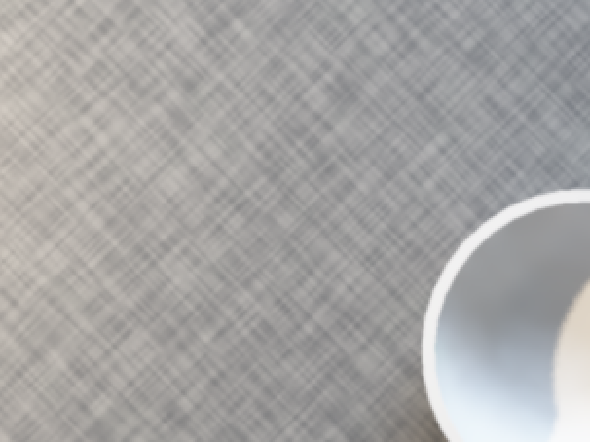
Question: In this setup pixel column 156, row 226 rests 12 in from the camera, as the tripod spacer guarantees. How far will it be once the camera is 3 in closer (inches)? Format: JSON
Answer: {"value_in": 9}

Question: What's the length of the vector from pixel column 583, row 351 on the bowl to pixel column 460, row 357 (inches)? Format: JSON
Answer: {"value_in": 1.9}

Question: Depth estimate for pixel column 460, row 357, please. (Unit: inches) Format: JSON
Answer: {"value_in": 10.7}

